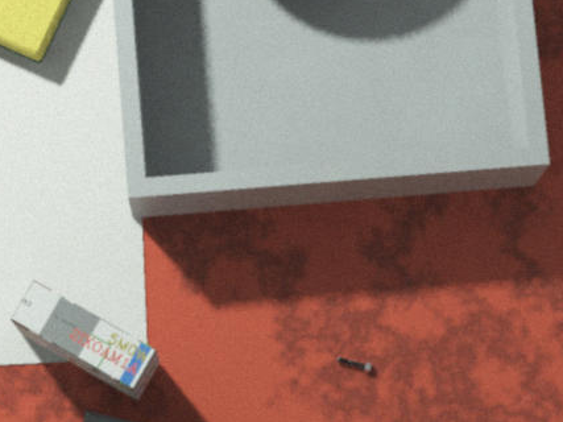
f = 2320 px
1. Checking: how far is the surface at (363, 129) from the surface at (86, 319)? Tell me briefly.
Around 0.23 m.
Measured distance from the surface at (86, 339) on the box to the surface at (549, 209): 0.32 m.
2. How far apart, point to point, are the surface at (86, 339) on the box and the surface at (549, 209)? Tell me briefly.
It's 0.32 m.
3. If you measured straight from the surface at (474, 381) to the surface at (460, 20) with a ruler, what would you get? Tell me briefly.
Straight line: 0.24 m.
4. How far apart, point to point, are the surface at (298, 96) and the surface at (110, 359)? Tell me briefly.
0.23 m
